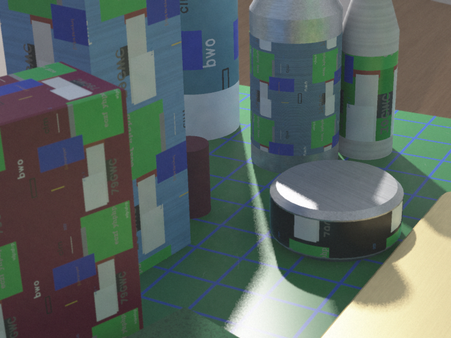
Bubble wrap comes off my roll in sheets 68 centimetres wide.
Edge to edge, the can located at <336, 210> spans 8.2 centimetres.
